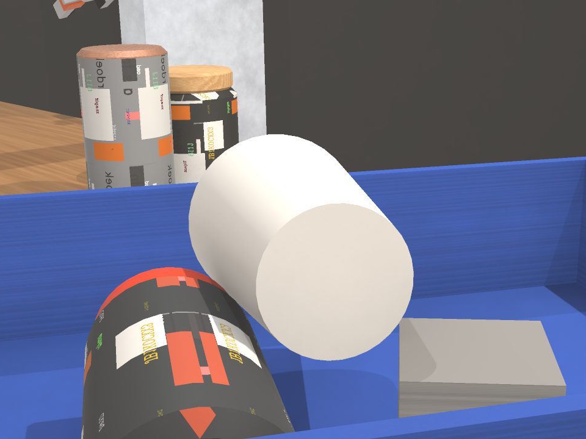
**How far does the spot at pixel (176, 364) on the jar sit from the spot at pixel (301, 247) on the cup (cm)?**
5.8 cm.

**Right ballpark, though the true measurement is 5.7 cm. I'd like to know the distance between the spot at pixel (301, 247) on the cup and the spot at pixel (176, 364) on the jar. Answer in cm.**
5.7 cm.

